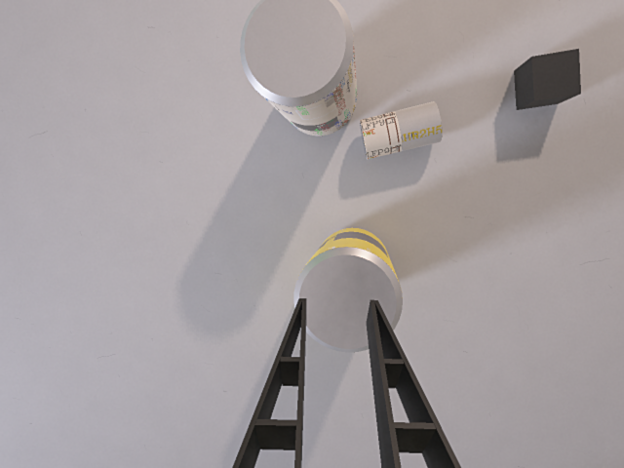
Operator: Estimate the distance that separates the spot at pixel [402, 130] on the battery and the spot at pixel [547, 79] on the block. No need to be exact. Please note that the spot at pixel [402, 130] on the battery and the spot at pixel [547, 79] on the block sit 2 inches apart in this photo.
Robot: 2 inches, as you mentioned.
